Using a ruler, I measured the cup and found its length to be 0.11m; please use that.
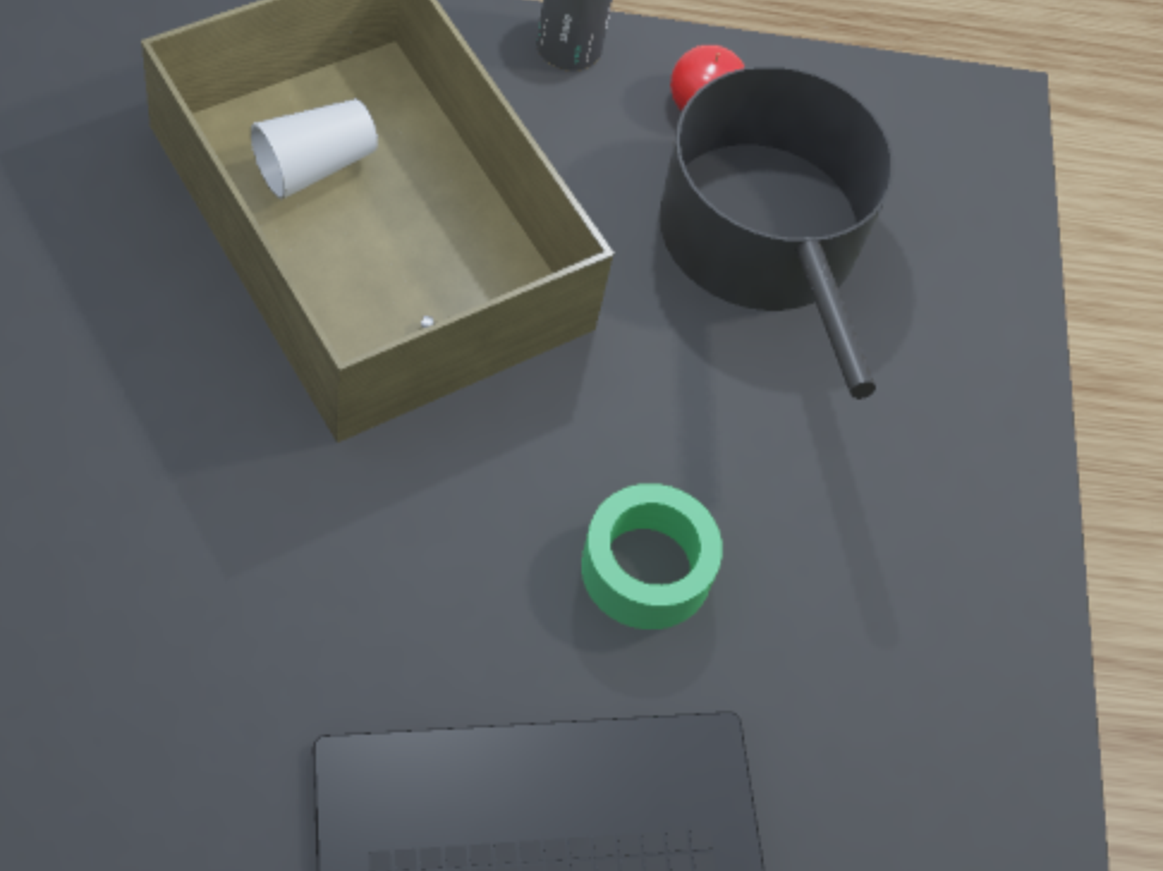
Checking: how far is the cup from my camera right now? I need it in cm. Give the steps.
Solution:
Physical size = 11.0 cm (as stated)
Endpoints: (258, 166), (365, 113)
Size in pixels = √((365 − 258)² + (166 − 113)²) = 119 px
Focal length ≈ 1920 px
Distance from the camera = focal length × physical size ÷ size in pixels = 1920 × 11.0 ÷ 119 = 177.5 cm
